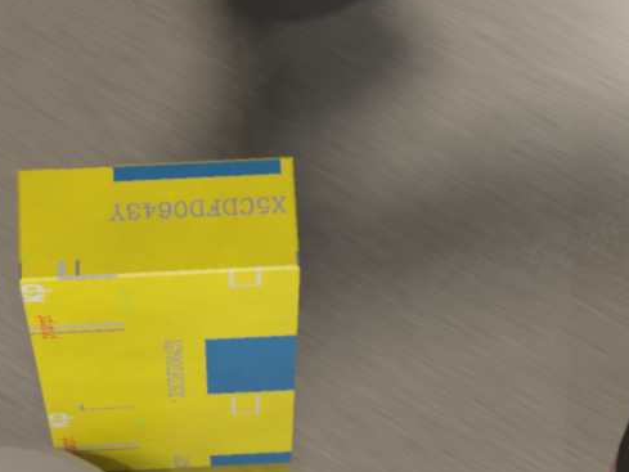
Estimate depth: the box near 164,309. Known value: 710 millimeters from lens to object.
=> 710 millimeters.
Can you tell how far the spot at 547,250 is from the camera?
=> 866 millimeters.
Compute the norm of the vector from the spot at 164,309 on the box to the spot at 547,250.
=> 195 millimeters.
